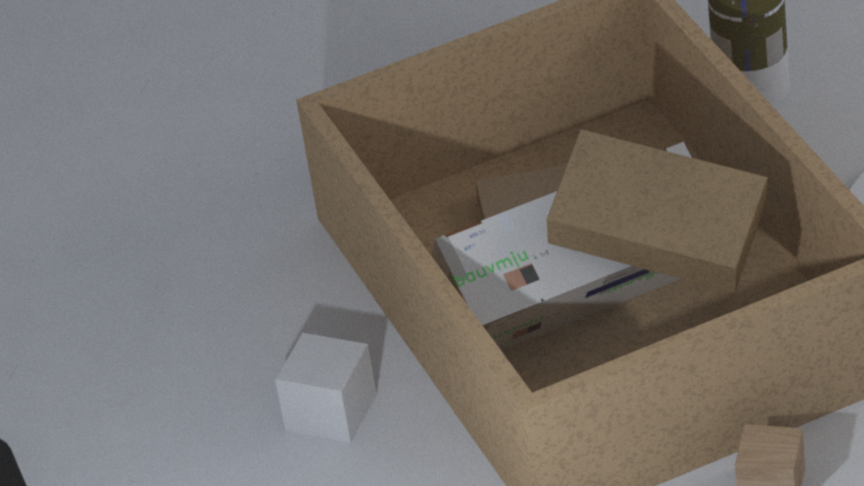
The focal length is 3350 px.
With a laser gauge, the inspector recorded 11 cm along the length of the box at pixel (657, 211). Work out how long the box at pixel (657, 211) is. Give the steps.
True size ≈ 11.0 cm (given)
No estimate is needed, so the answer is 11.0 cm.
